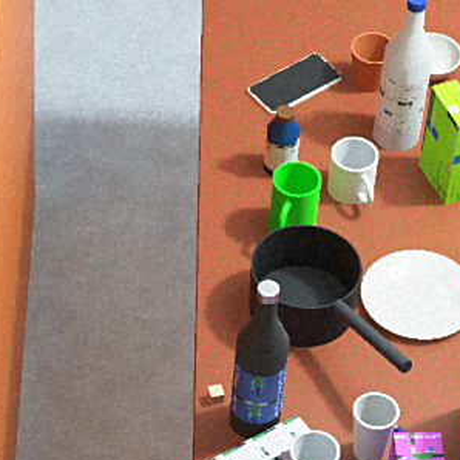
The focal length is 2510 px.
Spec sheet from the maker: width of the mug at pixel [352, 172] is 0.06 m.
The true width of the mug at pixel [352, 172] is 0.06 m.
